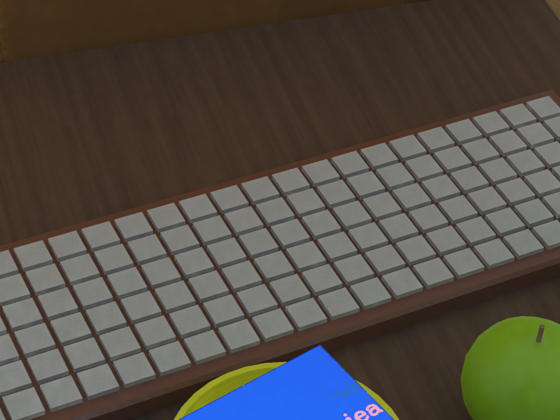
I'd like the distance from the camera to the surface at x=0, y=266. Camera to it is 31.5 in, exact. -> The z-distance from the camera to the surface at x=0, y=266 is 31.5 in.
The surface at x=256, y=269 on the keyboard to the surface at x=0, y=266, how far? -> In the real scene, the surface at x=256, y=269 on the keyboard and the surface at x=0, y=266 are separated by 5.3 in, point to point.
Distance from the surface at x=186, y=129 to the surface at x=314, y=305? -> The surface at x=314, y=305 and the surface at x=186, y=129 are 6.9 in apart.
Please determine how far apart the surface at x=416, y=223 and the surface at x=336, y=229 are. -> The direct distance between the surface at x=416, y=223 and the surface at x=336, y=229 works out to 1.8 in.
